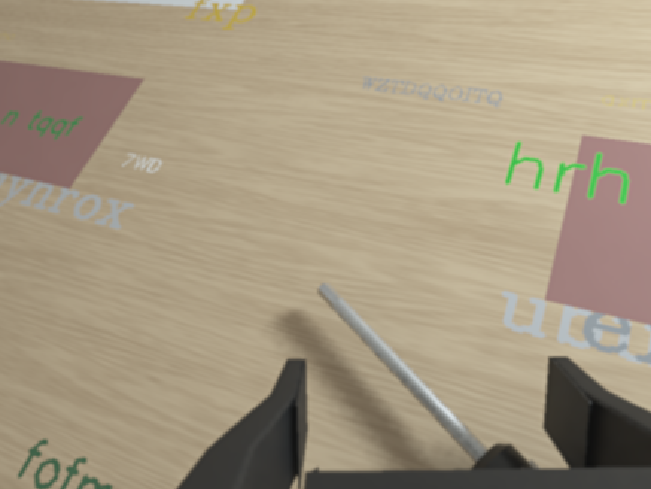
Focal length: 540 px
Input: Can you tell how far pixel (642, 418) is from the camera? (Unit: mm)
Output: 120 millimeters.
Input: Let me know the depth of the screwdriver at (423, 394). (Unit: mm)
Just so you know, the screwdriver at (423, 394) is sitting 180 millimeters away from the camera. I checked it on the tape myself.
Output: 180 millimeters.
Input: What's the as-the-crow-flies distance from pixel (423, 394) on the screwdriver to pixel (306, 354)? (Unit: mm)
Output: 52 millimeters.
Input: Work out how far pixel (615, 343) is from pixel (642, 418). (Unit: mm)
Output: 67 millimeters.
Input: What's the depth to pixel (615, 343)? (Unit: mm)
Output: 184 millimeters.
